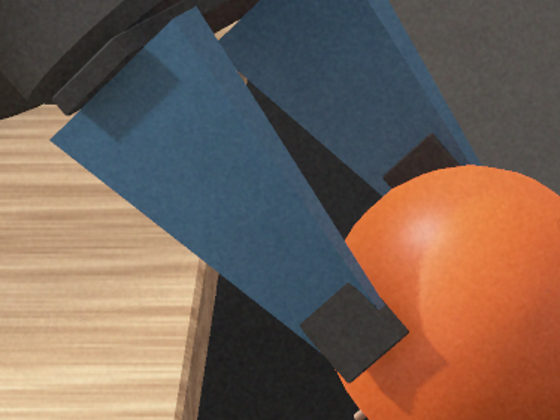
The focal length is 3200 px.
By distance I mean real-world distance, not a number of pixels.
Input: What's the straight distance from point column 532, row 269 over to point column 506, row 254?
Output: ~0.007 m
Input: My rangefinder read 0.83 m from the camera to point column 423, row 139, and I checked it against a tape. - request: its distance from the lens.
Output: 0.83 m
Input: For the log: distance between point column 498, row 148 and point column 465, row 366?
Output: ~1.924 m
